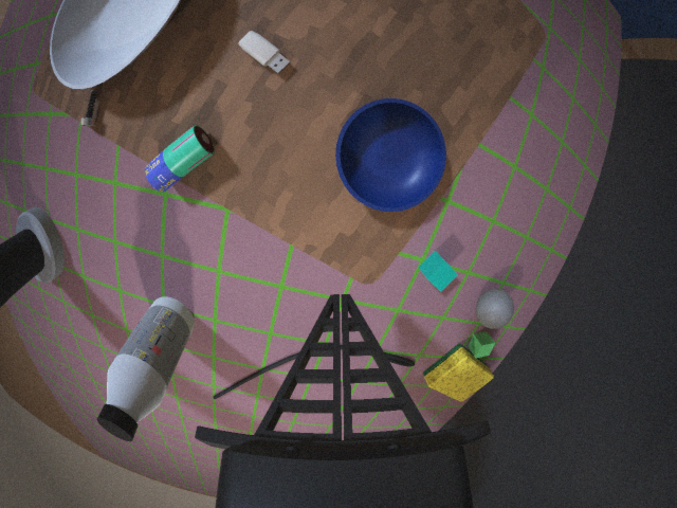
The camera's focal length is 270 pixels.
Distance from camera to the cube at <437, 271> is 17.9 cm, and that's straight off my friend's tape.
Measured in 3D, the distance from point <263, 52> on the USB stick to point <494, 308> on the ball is 24.5 cm.
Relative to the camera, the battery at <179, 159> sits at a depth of 12.6 cm.
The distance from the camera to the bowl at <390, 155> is 15.6 cm.
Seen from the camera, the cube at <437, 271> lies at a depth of 17.9 cm.
